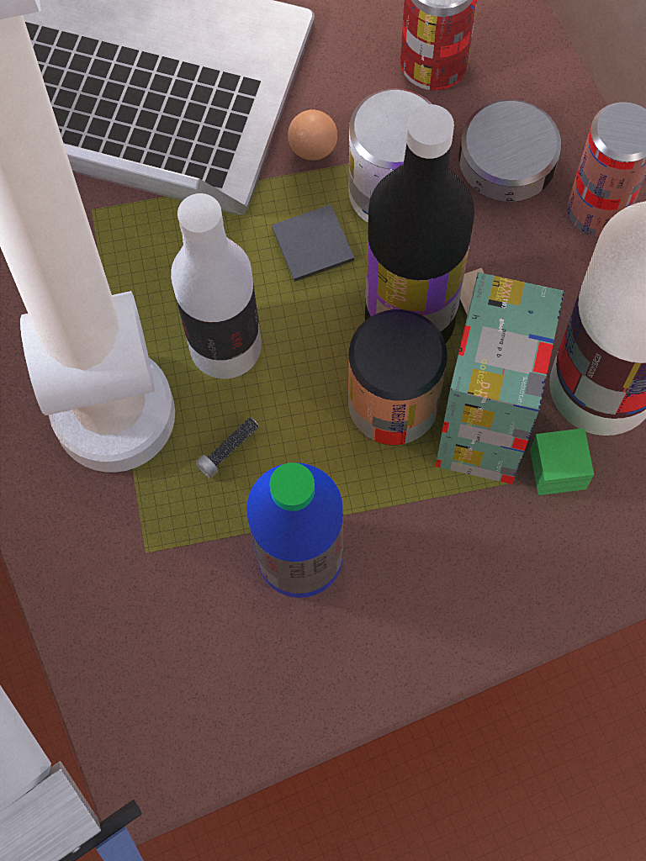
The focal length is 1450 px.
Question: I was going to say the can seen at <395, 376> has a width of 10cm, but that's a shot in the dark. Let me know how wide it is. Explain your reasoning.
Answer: Distance from the camera ~ 108.4 cm
Opposite edges: (348, 377), (443, 377)
Apparent size = 443 - 348 = 95 px
Actual size = distance from the camera * apparent size / focal length = 108.4 * 95 / 1450 = 7.1 cm
